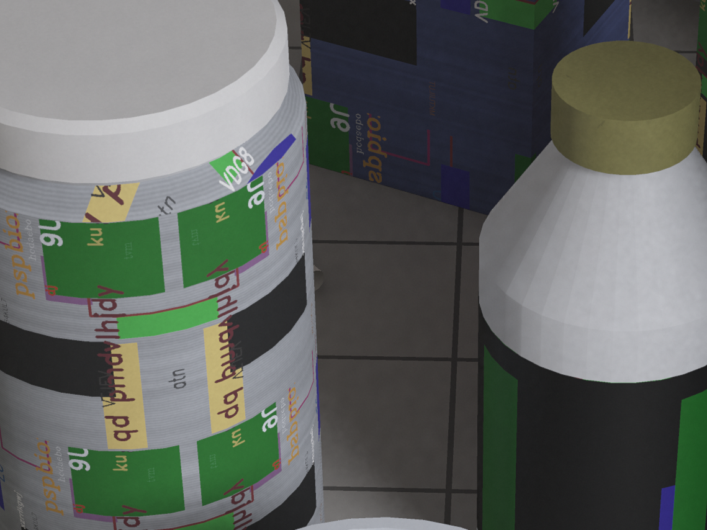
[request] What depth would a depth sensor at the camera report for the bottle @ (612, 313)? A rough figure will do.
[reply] 0.49 m
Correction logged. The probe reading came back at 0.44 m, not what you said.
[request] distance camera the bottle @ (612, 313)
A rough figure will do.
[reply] 0.44 m
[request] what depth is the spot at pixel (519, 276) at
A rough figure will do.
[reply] 0.45 m
